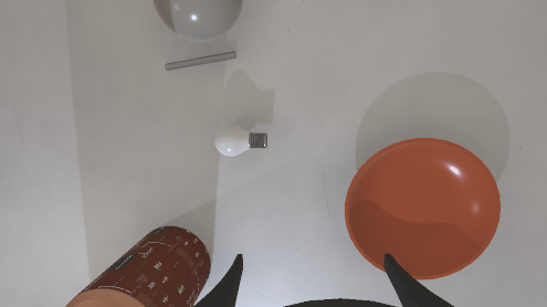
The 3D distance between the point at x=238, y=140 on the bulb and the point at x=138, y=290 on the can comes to 12.8 centimeters.
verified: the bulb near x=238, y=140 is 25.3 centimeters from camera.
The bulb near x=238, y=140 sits 25.3 centimeters from the camera.
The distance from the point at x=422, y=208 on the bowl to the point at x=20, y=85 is 36.5 centimeters.
